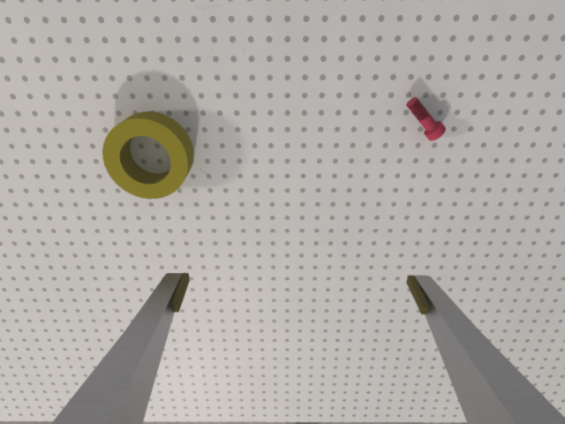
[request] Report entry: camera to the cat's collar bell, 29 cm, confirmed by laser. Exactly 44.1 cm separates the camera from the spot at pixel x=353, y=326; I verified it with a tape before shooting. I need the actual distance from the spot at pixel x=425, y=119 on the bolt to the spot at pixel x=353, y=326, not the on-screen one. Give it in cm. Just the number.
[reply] 23.6
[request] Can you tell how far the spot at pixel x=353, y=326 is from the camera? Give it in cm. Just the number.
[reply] 44.1
